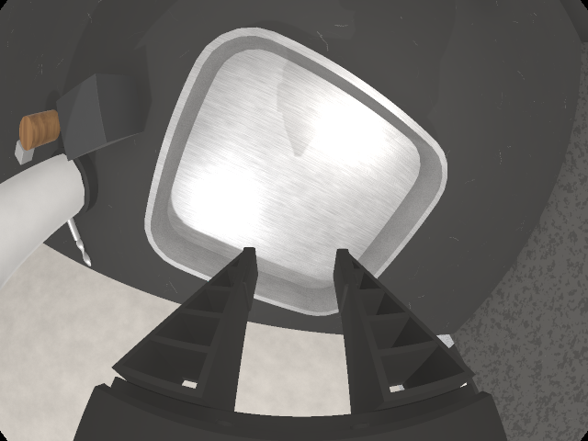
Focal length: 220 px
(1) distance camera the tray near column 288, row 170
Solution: ~201 millimeters
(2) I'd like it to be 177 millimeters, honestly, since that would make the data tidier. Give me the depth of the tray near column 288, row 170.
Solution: ~201 millimeters
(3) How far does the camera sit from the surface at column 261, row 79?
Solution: ~161 millimeters
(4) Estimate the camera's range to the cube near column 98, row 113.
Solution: ~110 millimeters
